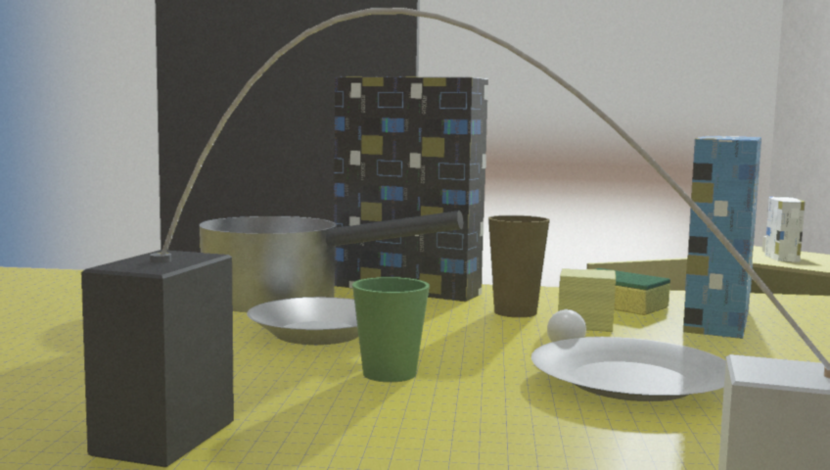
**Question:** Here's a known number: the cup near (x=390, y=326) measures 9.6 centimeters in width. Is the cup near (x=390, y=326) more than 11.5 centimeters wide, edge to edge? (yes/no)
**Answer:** no

